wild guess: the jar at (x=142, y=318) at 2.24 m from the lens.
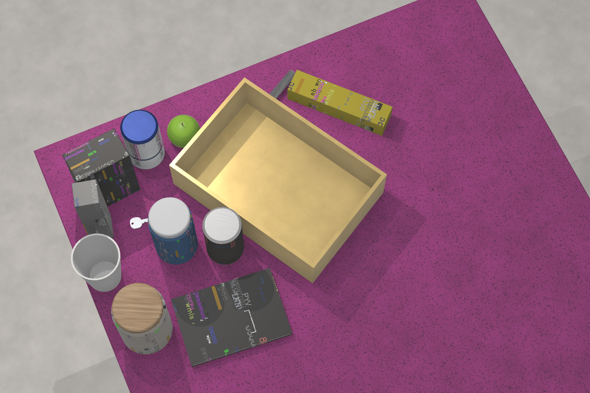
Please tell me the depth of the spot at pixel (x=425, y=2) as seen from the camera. I'd say 2.29 m.
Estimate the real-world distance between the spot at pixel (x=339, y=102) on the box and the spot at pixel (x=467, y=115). Estimated: 0.24 m.
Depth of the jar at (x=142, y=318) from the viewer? About 1.91 m from the camera.
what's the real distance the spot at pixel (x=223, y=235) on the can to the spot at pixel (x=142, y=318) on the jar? Around 0.2 m.
